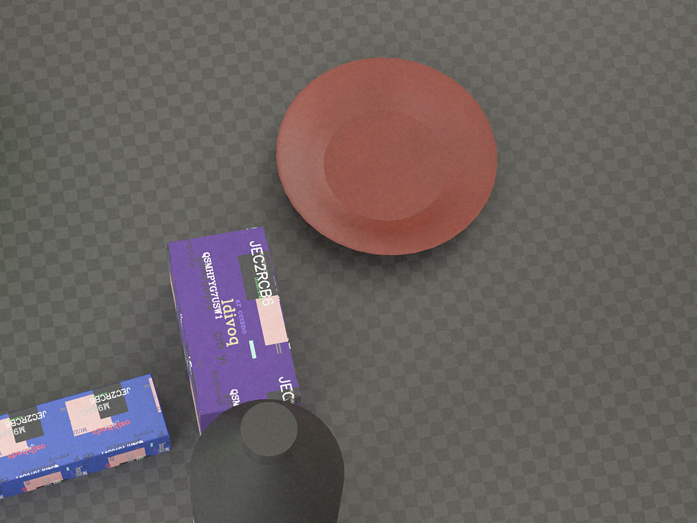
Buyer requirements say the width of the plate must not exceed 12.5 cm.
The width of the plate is 16.6 cm.
